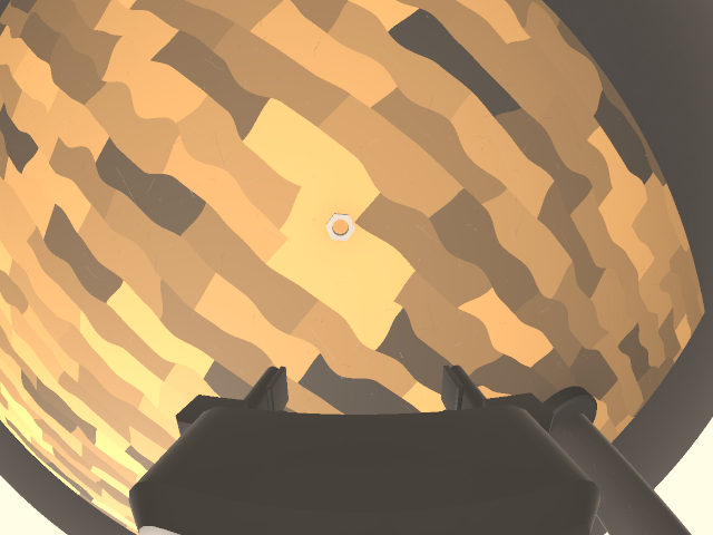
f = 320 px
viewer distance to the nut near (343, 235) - 195 mm
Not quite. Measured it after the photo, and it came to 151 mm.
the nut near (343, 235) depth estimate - 151 mm
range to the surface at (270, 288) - 162 mm
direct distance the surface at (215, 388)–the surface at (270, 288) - 79 mm
